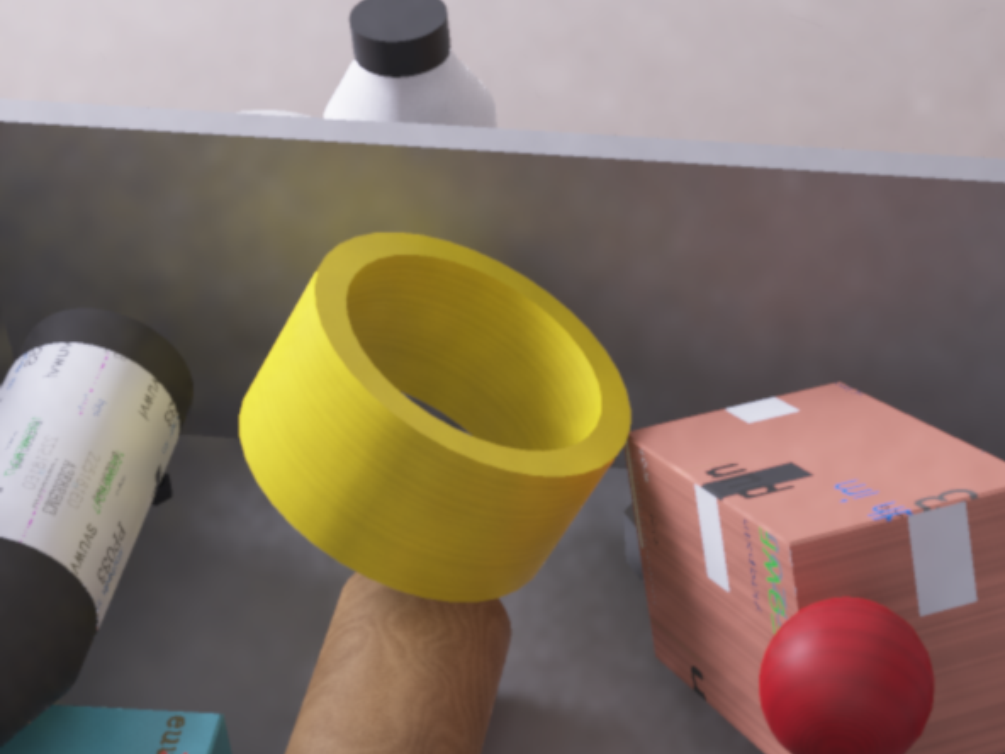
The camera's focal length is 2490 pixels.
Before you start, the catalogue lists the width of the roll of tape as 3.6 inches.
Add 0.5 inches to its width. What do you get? 4.1 inches
